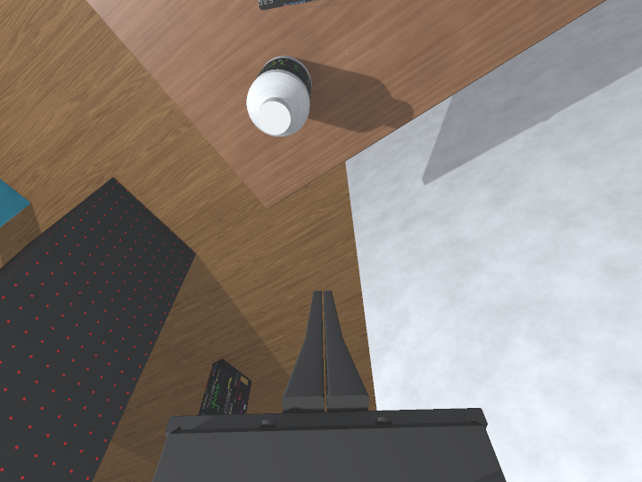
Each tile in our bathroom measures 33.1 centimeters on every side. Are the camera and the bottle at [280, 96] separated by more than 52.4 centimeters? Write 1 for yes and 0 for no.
0
